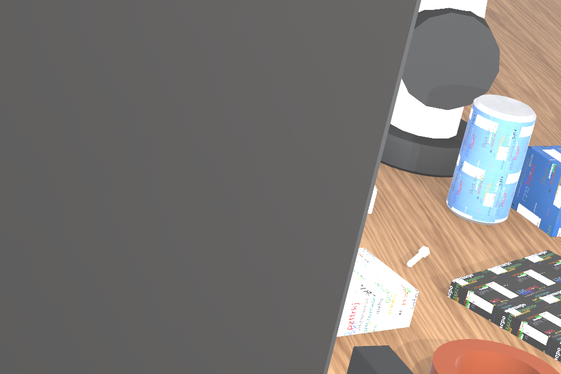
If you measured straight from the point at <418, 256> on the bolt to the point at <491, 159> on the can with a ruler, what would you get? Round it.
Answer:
16 cm
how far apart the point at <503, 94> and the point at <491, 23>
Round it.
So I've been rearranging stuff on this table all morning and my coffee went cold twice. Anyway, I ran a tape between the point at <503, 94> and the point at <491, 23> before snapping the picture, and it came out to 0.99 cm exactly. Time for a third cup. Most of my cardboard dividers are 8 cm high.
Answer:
It looks closer to 34 cm, so I'd double-check that 0.99 cm.
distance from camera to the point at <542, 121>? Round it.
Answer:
198 cm
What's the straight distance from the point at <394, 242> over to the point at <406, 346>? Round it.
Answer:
21 cm
